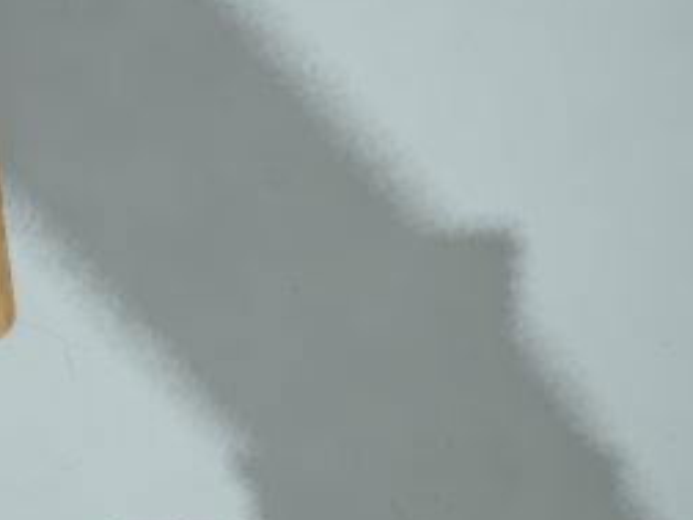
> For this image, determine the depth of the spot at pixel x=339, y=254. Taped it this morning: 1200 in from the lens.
I think there's been a mix-up: it looks like 15 in, not 1200 in.
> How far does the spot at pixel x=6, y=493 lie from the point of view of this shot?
I'd estimate 14.6 in.
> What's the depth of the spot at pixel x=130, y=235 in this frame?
Depth: 14.4 in.
